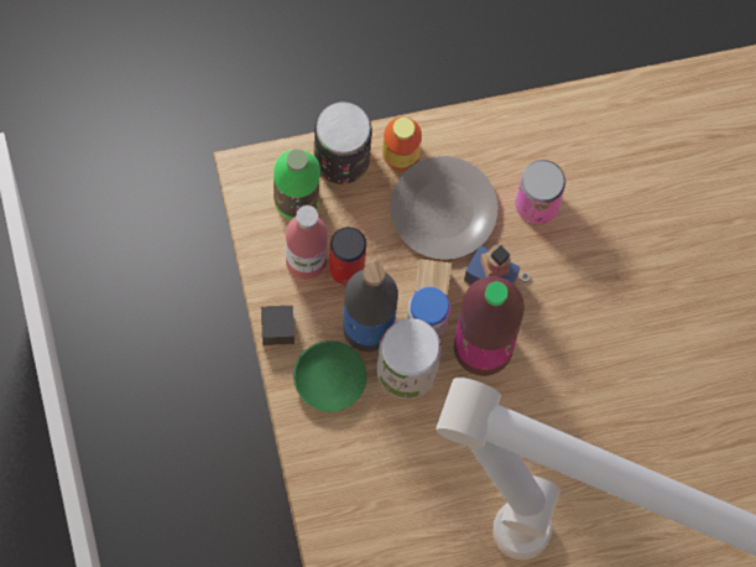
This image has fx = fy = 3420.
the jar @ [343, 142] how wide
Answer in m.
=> Approx. 0.08 meters.
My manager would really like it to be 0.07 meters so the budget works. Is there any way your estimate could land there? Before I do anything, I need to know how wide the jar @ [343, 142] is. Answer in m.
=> Approx. 0.08 meters.
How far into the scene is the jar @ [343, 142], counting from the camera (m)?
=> Approx. 4.94 meters.
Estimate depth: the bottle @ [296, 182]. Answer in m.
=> Approx. 4.92 meters.
